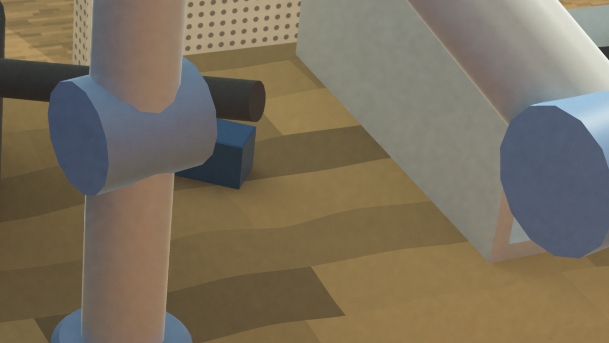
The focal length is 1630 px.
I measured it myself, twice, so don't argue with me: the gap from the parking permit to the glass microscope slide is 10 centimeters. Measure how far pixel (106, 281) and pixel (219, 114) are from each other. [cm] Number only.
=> 11.3
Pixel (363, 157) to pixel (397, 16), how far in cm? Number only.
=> 9.8
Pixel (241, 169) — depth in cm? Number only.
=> 102.1
